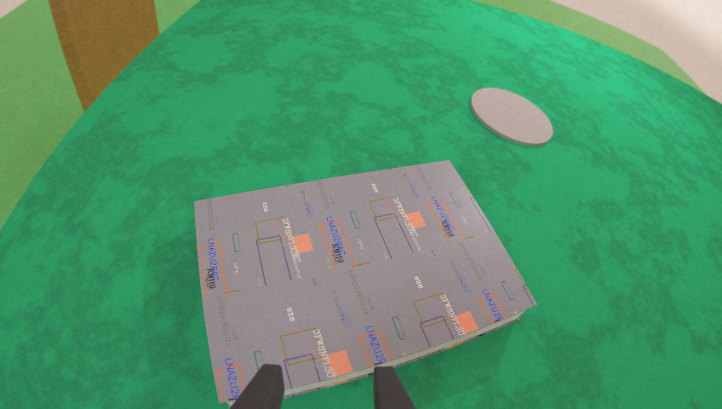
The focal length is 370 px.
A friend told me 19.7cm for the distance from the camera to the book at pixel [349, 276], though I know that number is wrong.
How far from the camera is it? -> 20.5cm
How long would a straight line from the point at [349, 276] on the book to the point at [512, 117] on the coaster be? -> 27.9cm
